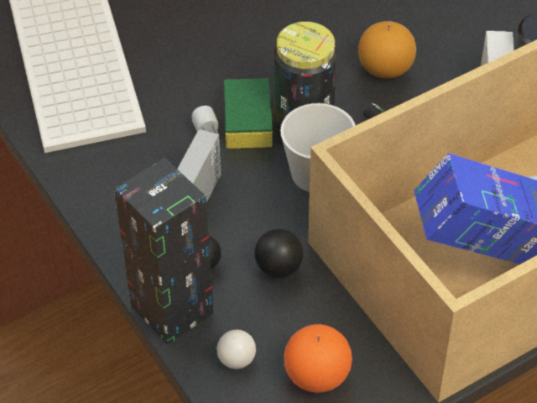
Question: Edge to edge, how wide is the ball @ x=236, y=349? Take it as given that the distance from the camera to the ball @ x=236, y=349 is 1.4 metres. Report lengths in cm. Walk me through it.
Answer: Distance from the camera ≈ 140.0 cm (from the question)
Opposite edges: (217, 349), (255, 349)
Span in the image = 255 − 217 = 38 px
Focal length ≈ 1370 px
Physical span = distance from the camera × span in the image / focal length = 140.0 × 38 / 1370 = 3.9 cm
